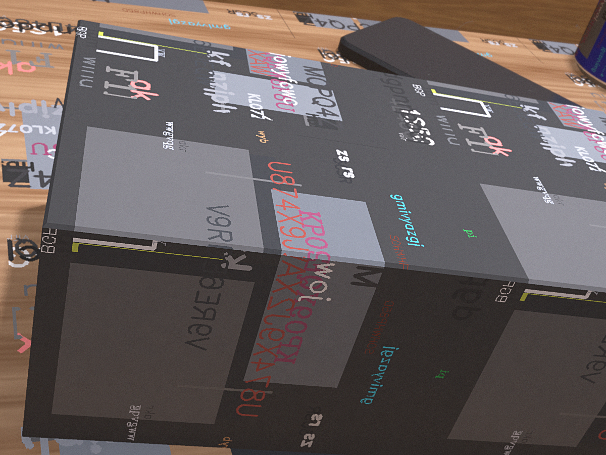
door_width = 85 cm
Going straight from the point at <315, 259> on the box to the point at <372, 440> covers 7 cm.
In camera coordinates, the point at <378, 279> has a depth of 20 cm.
